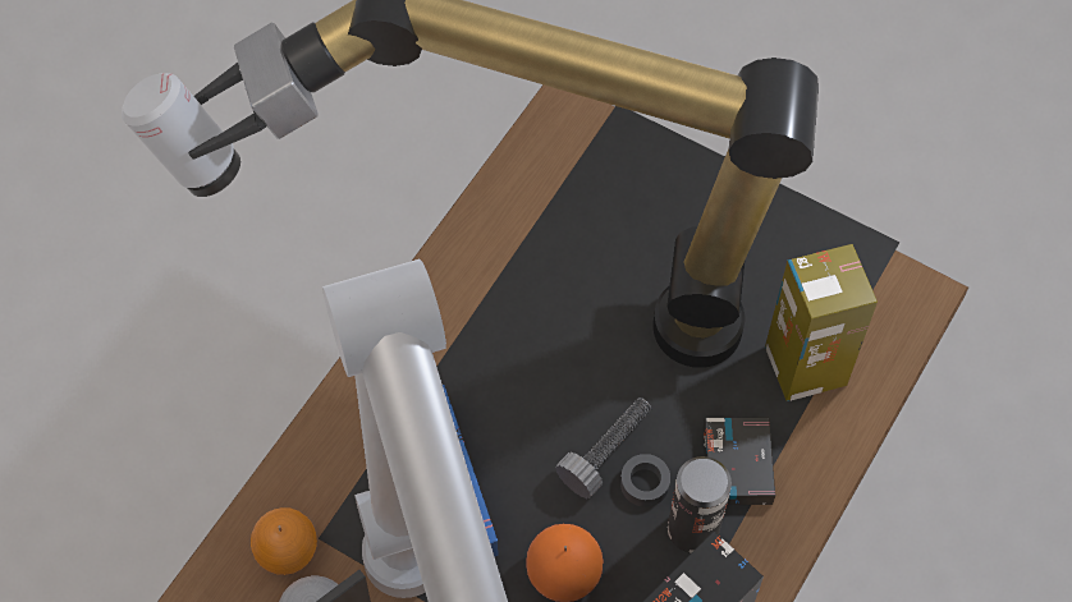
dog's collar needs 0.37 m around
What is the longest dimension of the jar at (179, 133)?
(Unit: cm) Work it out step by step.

Depth ≈ 180.8 cm
Opposite edges: (137, 83), (225, 186)
Size in the image = √((225 − 137)² + (186 − 83)²) = 135 px
Focal length ≈ 1840 px
Physical size = depth × size in the image ÷ focal length = 180.8 × 135 ÷ 1840 = 13.3 cm
